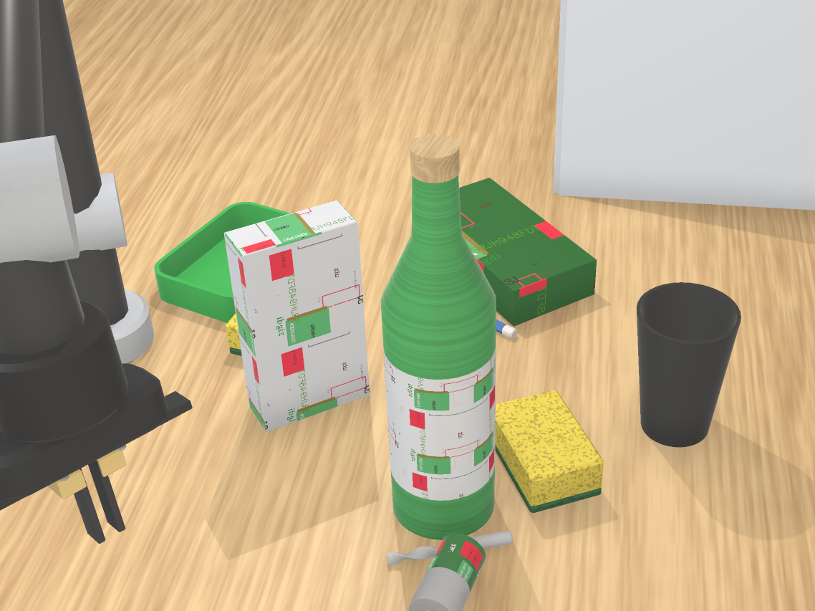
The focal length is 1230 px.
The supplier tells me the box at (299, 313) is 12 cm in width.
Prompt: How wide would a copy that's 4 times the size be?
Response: 48 cm.

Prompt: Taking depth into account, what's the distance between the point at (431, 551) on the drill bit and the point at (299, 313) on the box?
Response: Approximately 25.4 cm.

